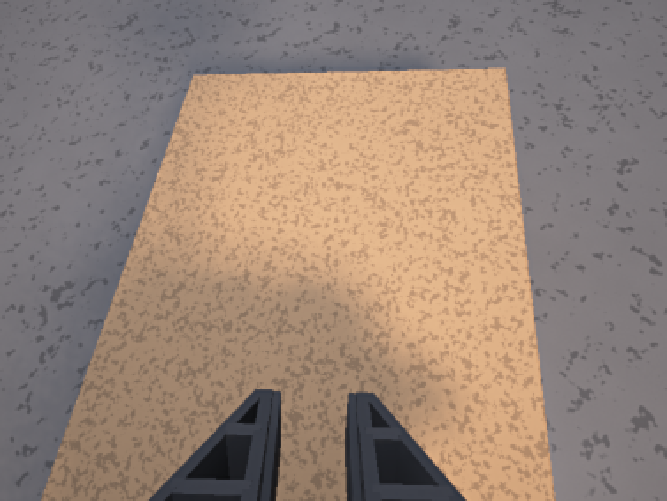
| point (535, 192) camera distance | 0.266 metres. |
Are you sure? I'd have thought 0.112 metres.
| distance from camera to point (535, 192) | 0.266 metres. |
